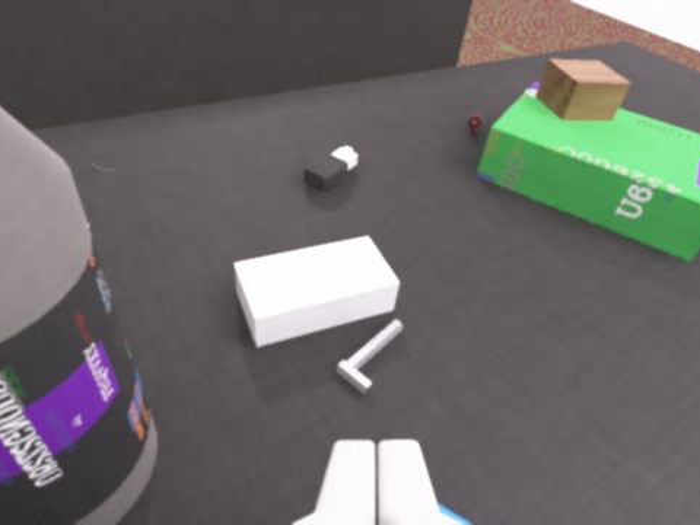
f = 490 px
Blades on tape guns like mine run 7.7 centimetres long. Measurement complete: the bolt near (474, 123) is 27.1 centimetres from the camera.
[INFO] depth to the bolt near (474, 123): 27.1 centimetres
